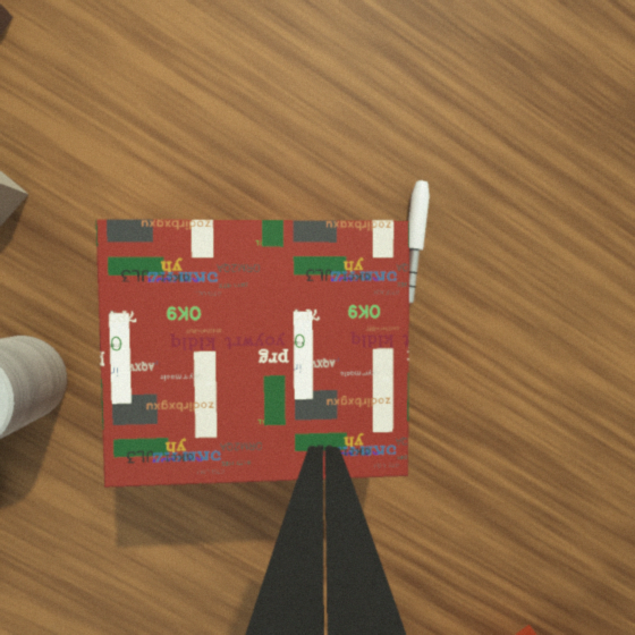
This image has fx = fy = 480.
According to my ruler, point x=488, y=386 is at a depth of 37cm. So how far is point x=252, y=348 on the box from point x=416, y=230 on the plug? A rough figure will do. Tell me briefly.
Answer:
It comes to 16cm.
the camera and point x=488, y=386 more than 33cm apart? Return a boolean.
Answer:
true
